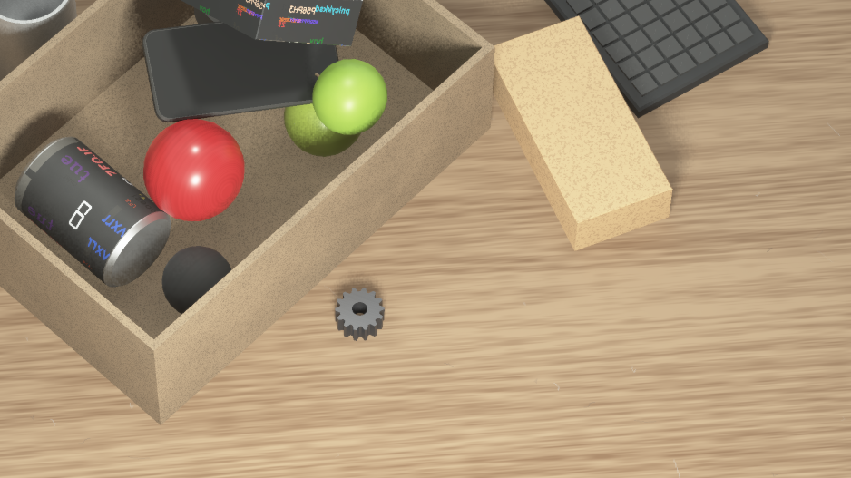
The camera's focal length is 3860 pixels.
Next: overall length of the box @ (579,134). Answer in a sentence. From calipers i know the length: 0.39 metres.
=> The true length of the box @ (579,134), not its pixel size, is 0.39 metres.
